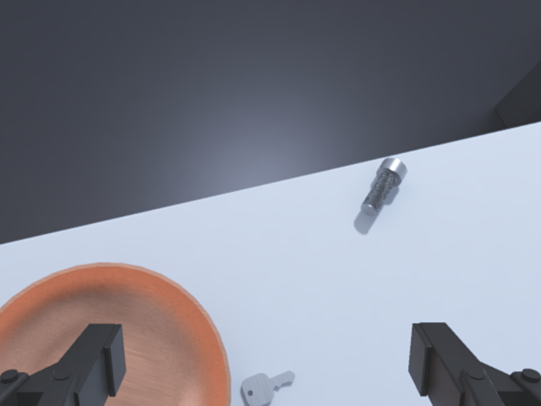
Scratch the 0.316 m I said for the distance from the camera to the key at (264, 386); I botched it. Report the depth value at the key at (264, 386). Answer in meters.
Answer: 0.36
